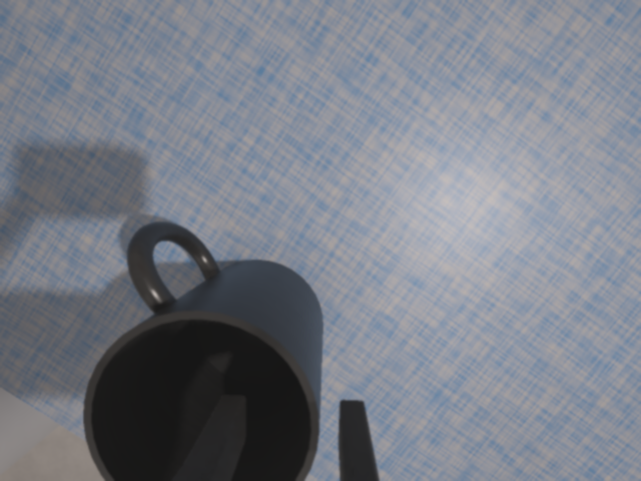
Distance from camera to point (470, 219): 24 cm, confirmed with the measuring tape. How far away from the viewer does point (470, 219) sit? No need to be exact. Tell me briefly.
Based on your figure, 24 cm.
